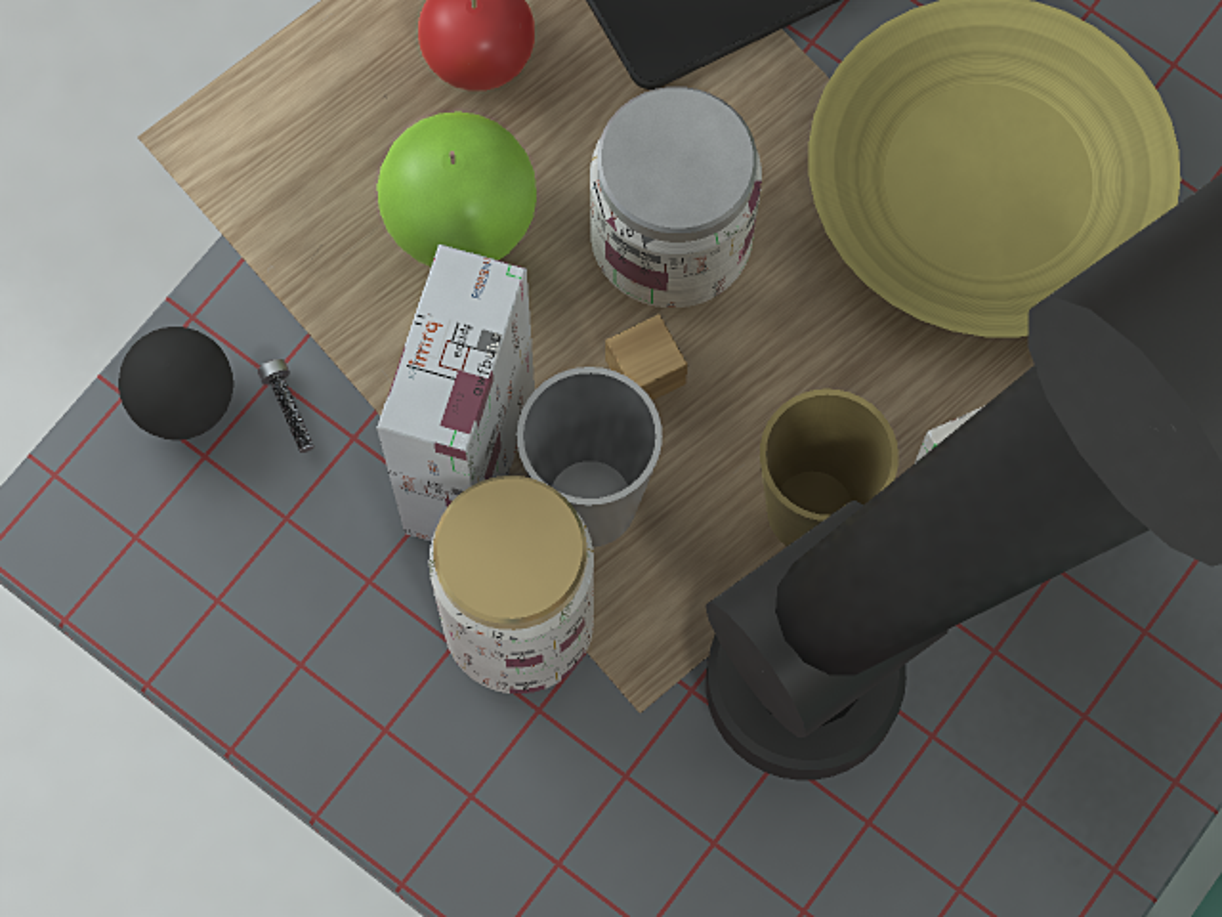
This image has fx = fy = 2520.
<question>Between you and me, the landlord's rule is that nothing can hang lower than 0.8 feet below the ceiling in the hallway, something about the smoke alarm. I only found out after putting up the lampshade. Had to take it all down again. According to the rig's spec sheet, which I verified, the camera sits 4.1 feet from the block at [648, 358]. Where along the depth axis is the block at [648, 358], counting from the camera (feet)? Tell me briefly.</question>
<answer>In camera coordinates, the block at [648, 358] has a depth of 4.1 feet.</answer>
